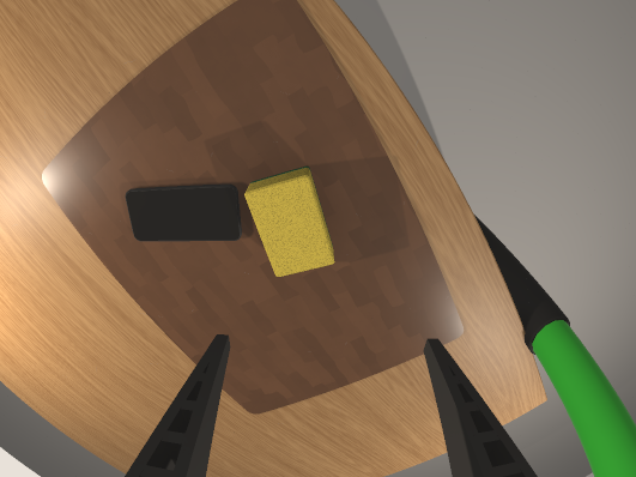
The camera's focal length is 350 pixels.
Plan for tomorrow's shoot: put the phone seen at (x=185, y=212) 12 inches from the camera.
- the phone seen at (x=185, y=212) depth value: 16.1 inches.
